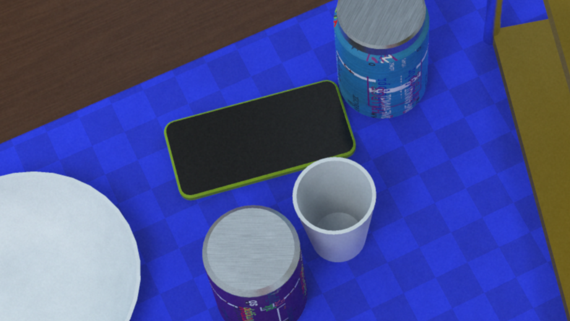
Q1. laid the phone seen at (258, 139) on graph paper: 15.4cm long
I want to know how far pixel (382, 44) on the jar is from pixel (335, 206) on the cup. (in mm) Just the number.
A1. 153

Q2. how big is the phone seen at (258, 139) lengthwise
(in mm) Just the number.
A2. 154

